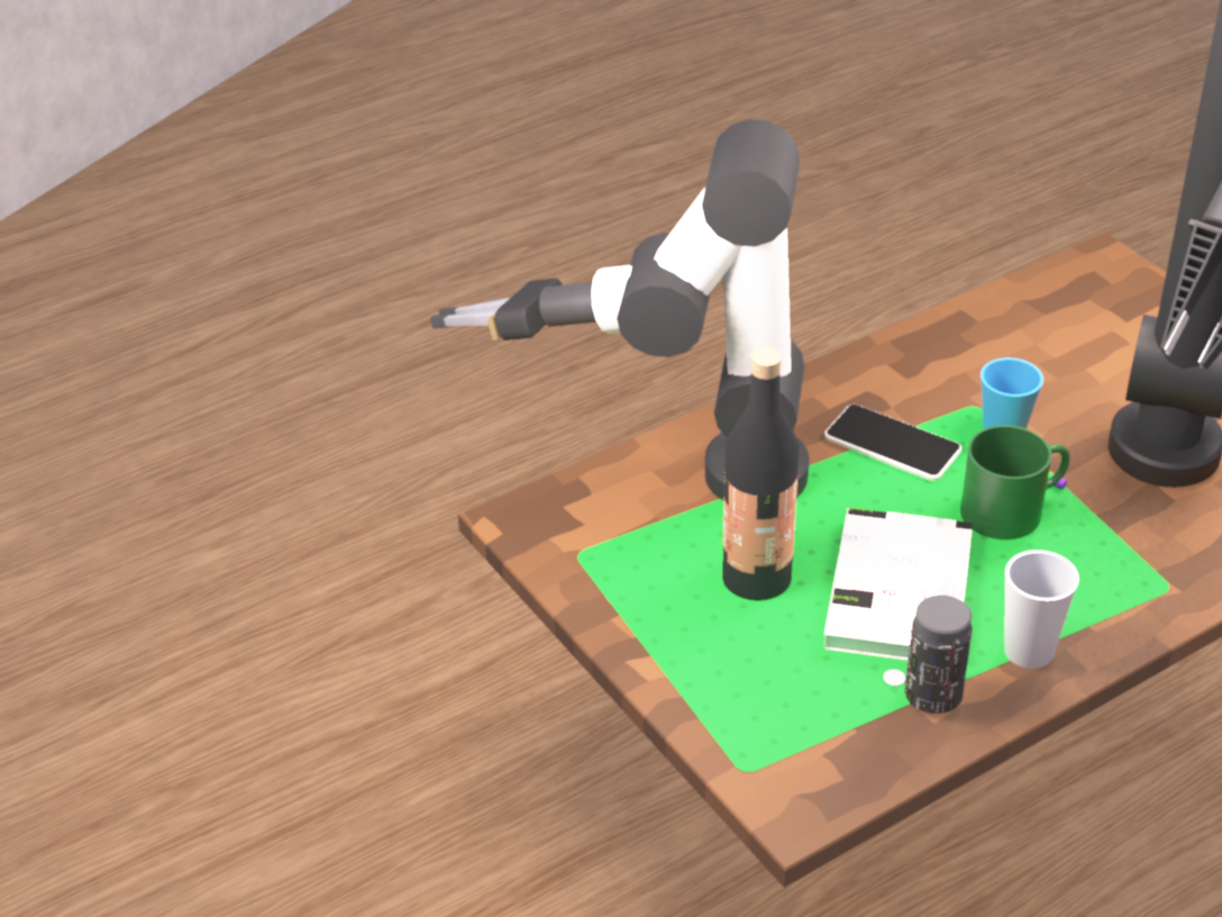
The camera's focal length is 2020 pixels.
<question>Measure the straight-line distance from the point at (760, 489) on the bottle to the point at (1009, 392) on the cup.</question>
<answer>approx. 0.46 m</answer>
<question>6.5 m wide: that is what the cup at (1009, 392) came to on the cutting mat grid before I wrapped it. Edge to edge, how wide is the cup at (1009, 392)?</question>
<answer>I think there's been a mix-up: it looks like 0.06 m, not 6.5 m.</answer>
